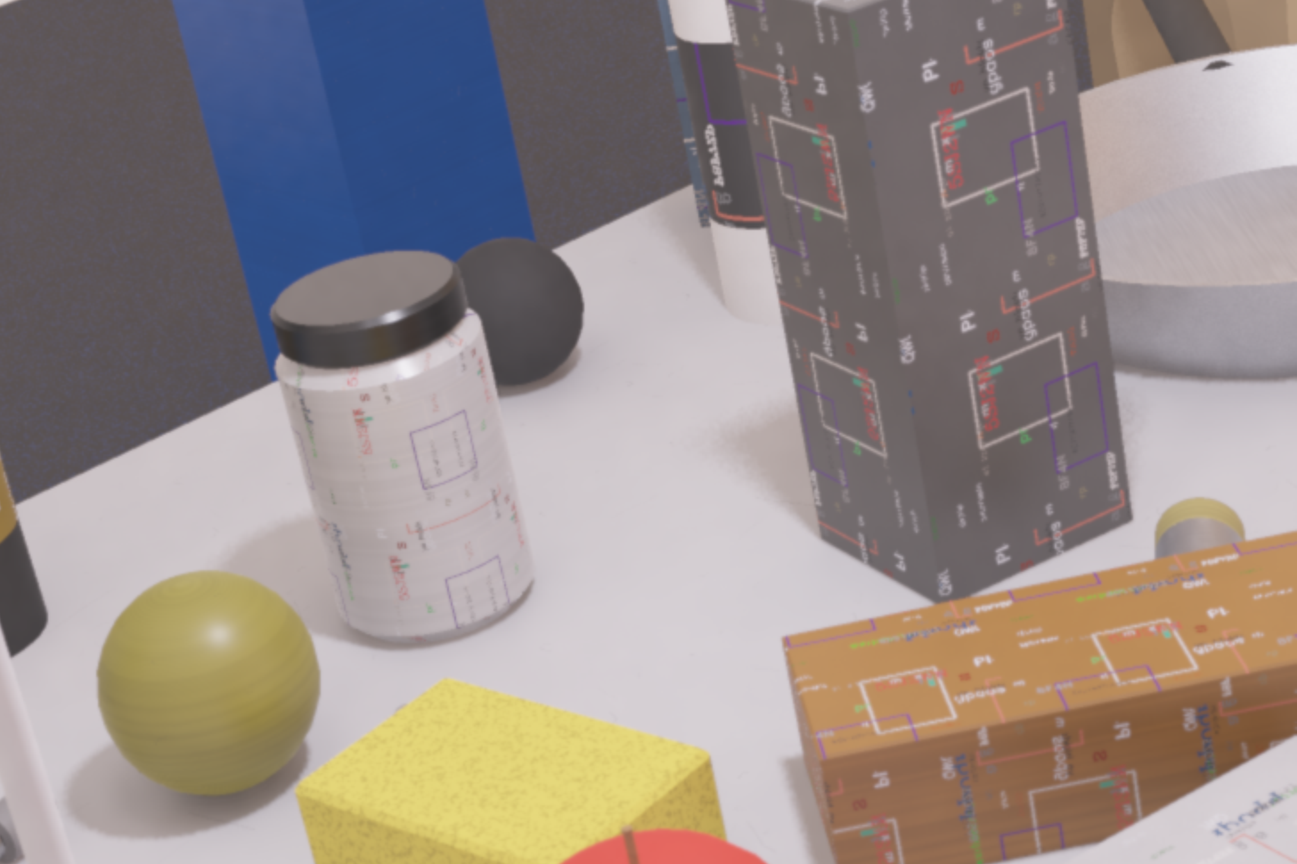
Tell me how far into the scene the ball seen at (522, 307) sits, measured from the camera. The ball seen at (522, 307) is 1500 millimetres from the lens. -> The distance from the camera to the ball seen at (522, 307) is 1500 millimetres.
